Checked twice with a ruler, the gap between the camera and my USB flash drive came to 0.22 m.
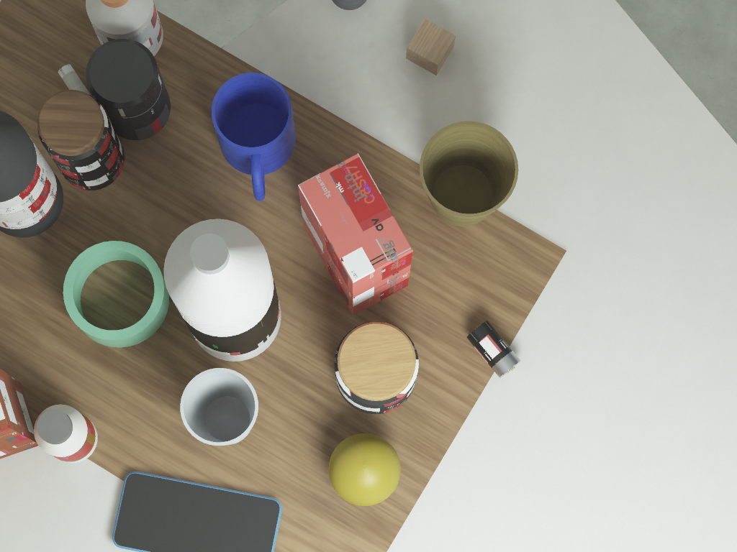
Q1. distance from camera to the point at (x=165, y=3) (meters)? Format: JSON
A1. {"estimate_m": 2.68}

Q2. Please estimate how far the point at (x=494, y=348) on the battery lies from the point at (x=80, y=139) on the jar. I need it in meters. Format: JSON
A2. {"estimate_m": 0.43}

